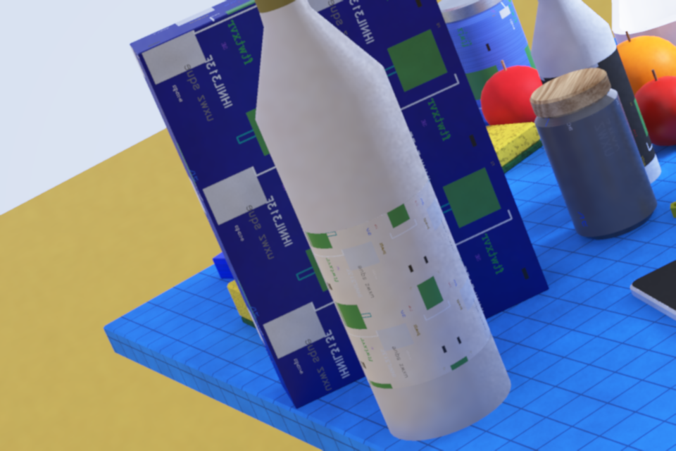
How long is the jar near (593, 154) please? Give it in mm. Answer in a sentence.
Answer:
The longest visible dimension of the jar near (593, 154) is 131 mm.
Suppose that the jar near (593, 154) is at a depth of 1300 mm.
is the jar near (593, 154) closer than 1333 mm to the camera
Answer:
yes
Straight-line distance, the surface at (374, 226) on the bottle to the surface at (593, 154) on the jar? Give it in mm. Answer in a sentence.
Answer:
The straight-line distance between the surface at (374, 226) on the bottle and the surface at (593, 154) on the jar is 273 mm.
